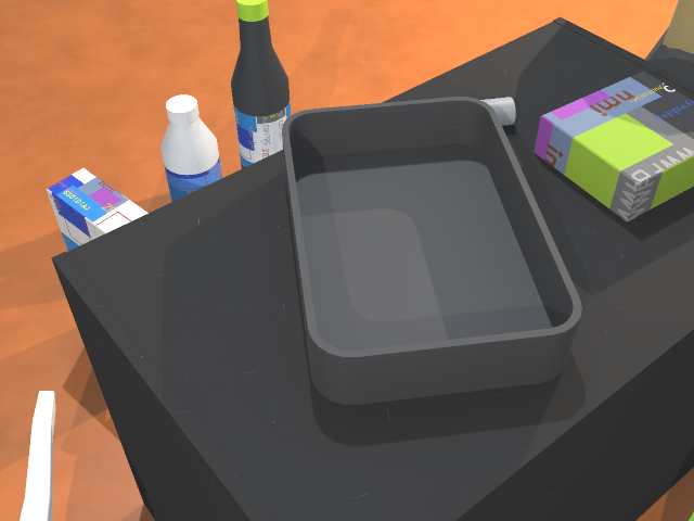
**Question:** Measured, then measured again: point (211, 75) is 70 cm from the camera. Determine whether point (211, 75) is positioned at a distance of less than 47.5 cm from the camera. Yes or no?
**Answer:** No

